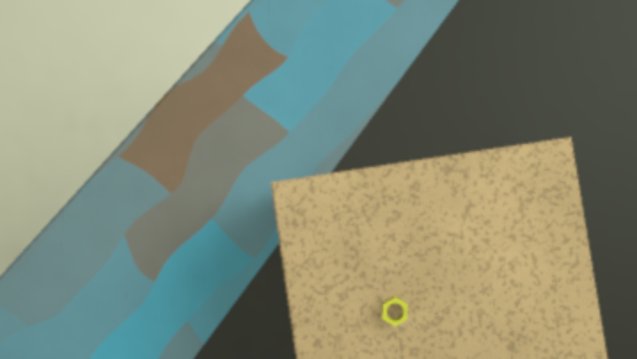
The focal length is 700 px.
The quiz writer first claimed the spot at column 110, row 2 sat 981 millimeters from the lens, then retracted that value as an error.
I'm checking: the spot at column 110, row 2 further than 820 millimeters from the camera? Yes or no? Yes.
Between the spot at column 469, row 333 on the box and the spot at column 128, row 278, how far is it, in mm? 176 millimeters.
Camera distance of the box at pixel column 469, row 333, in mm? 274 millimeters.
